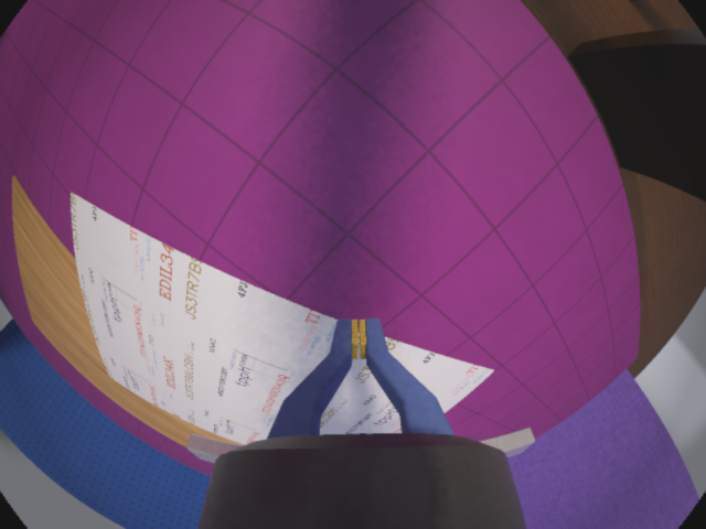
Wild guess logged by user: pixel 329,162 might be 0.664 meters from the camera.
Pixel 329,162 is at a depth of 0.091 meters.
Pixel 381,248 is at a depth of 0.107 meters.
